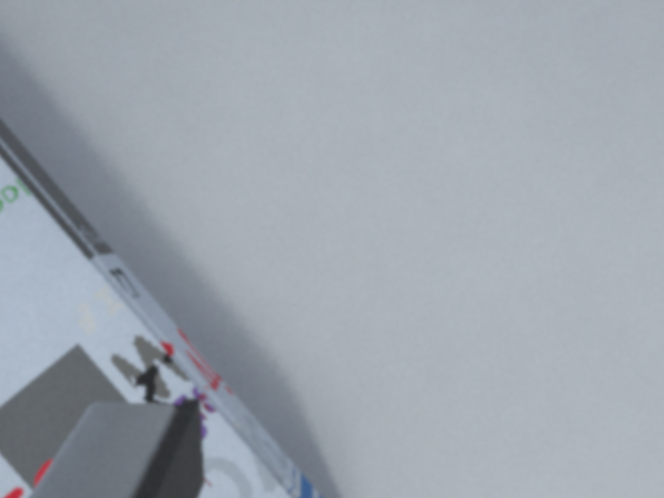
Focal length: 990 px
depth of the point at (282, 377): 6 inches.
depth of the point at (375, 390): 6 inches.
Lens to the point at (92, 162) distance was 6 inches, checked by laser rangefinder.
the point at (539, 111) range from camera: 6.1 inches.
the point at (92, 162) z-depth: 6 inches.
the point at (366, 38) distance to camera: 6 inches.
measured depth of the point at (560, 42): 6.1 inches.
